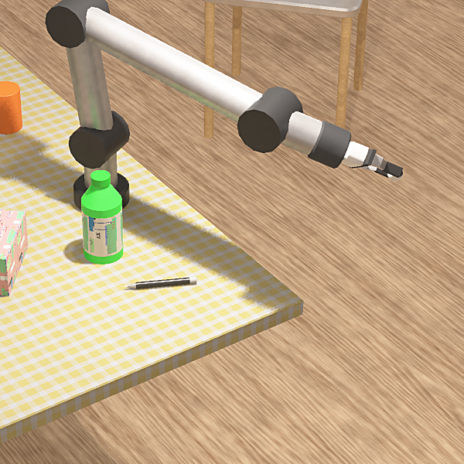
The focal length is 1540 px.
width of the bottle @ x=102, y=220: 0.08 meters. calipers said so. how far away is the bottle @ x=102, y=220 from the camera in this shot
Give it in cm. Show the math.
True size ~ 8.0 cm (your figure)
Opposite edges: (82, 217), (121, 216)
Apparent size = sqrt((121 - 82)**2 + (217 - 216)**2) = 39 px
Depth = focal length * true size / apparent size = 1540 * 8.0 / 39 = 315.9 cm
